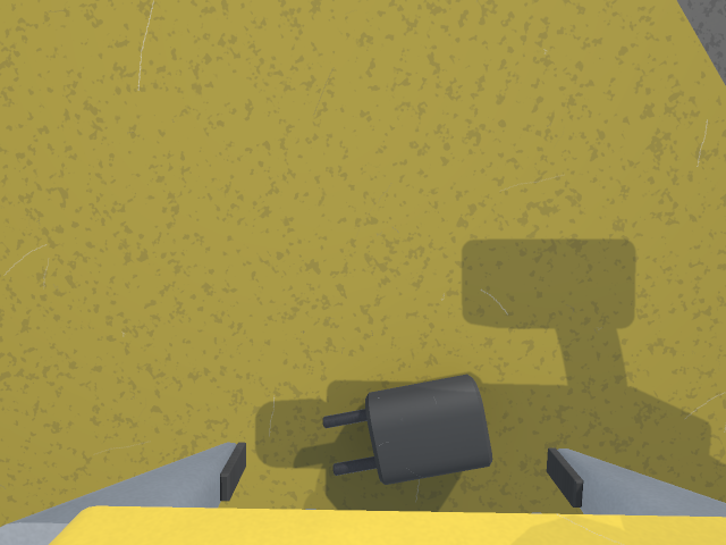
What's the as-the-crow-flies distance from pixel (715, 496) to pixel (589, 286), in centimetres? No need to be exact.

~10 centimetres

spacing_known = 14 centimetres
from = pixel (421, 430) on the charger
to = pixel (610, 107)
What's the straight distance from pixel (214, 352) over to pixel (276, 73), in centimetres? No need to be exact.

~11 centimetres

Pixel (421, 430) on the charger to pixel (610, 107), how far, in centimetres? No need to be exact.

14 centimetres

